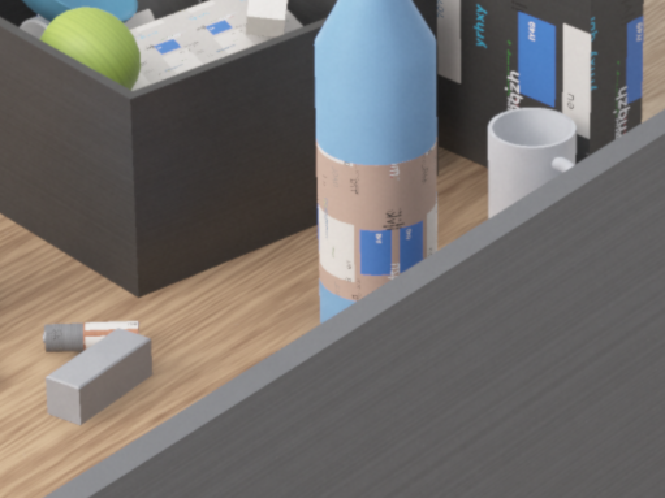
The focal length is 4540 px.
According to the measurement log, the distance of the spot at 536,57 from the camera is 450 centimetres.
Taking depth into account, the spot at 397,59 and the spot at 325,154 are 13 centimetres apart.
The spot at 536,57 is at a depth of 450 centimetres.
